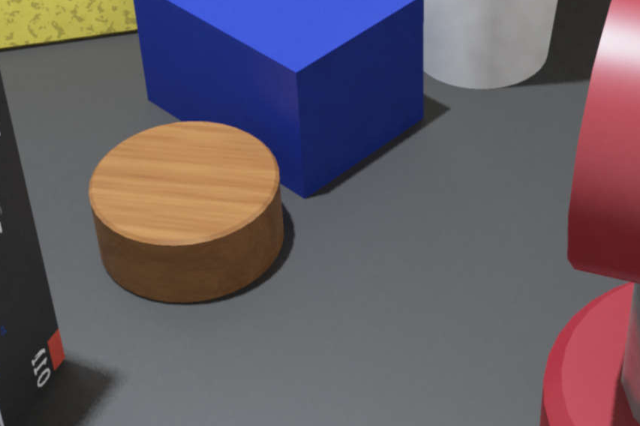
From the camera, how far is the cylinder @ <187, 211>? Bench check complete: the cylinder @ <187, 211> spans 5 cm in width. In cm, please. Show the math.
Physical span = 5.0 cm (as stated)
Edges: (93, 219), (280, 204)
Apparent span = √((280 - 93)² + (219 - 204)²) = 188 px
Focal length ≈ 1420 px
Distance = focal length × physical span / apparent span = 1420 × 5.0 / 188 = 37.8 cm
